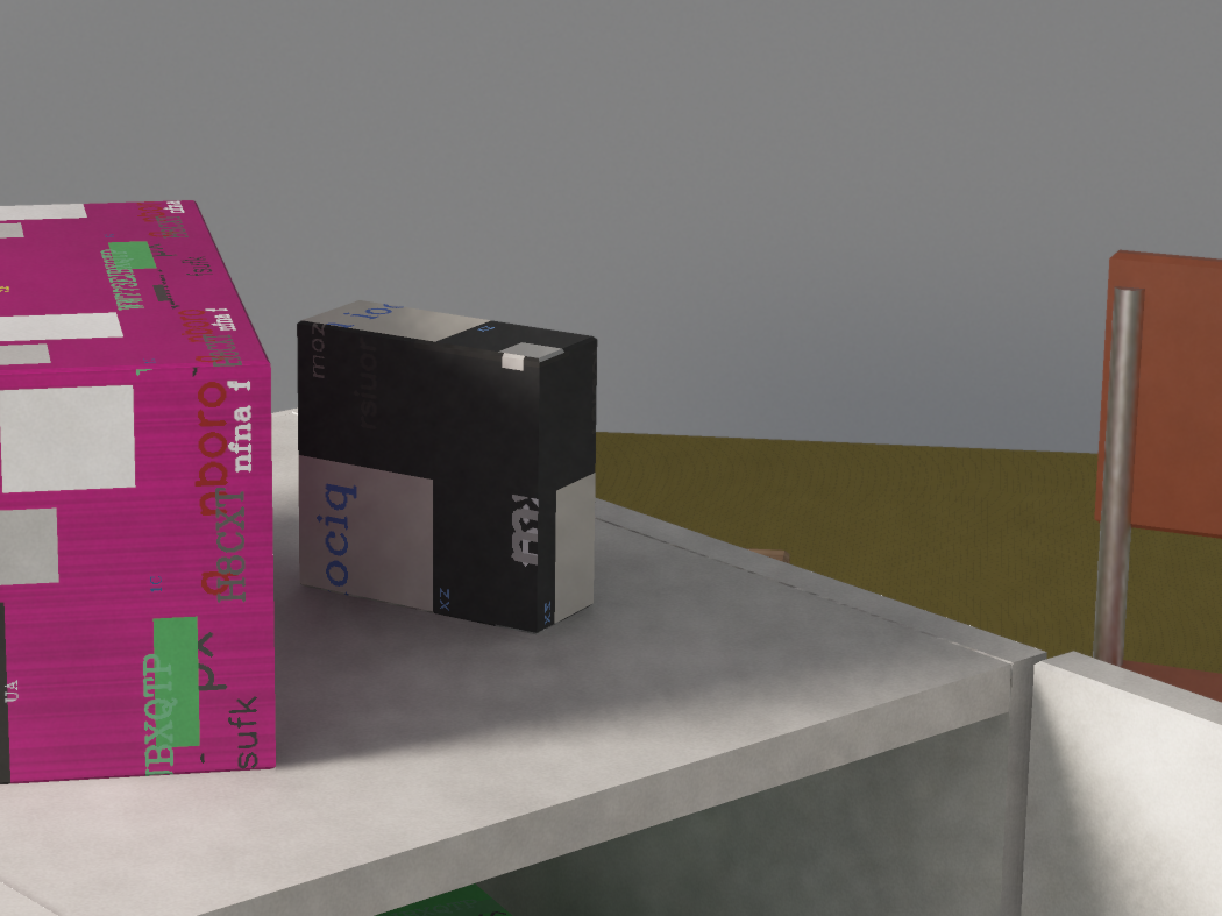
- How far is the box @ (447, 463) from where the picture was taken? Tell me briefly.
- Somewhere near 85cm.
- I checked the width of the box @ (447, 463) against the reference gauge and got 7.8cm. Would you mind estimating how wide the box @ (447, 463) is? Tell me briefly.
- That's given as 7.8cm.
